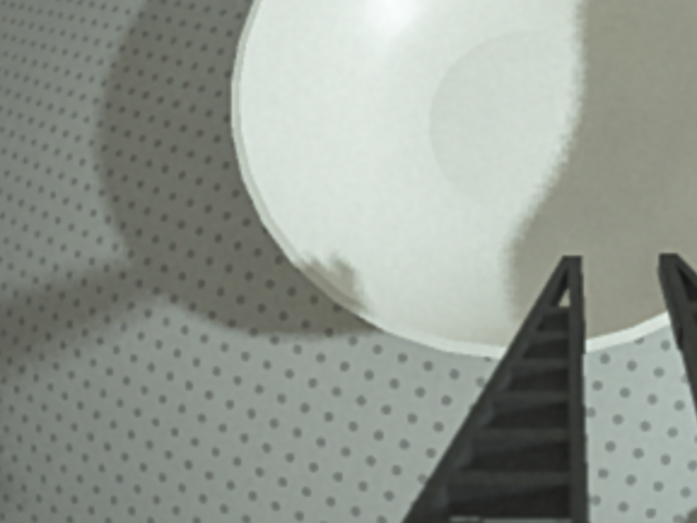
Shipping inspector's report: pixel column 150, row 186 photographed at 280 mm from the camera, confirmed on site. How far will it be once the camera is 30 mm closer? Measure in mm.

250 mm

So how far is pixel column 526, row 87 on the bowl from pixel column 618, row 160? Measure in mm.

44 mm

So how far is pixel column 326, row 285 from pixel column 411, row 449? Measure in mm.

74 mm

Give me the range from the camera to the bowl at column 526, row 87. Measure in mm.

237 mm

